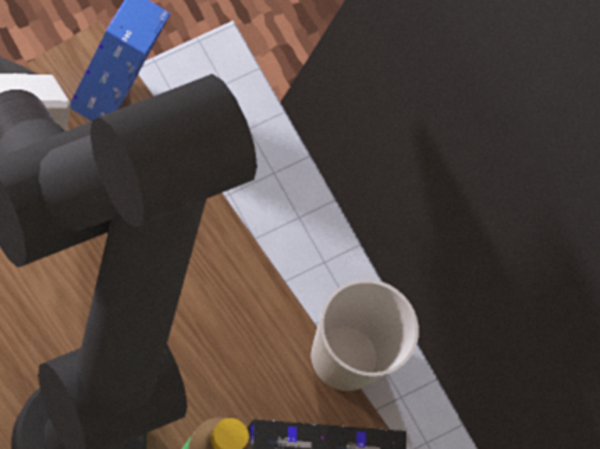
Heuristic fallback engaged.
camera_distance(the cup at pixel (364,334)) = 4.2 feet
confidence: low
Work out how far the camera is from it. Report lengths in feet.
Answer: Around 12.7 feet
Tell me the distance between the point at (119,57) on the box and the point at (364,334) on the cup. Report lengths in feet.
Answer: Around 1.1 feet
